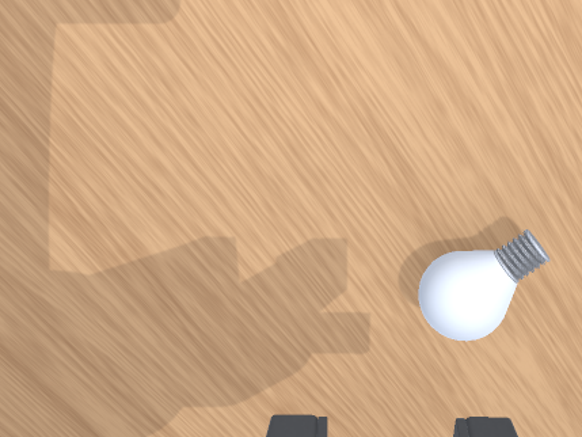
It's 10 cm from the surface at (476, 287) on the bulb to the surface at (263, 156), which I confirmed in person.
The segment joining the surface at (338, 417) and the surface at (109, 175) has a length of 17 cm.
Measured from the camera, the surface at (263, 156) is 25 cm away.
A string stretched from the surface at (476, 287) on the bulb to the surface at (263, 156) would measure 10 cm.
